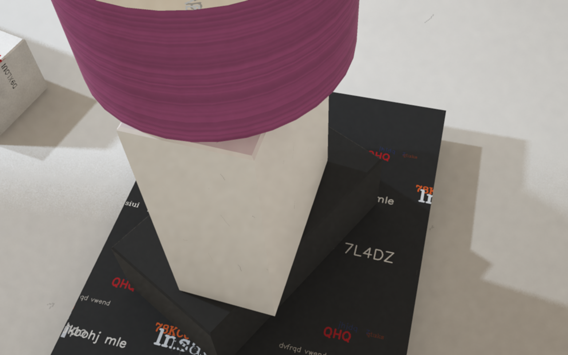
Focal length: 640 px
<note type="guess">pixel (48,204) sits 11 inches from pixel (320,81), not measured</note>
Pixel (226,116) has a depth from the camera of 6 inches.
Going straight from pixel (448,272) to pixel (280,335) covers 3 inches.
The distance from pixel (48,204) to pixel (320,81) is 9 inches.
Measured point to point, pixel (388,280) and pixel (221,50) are 6 inches apart.
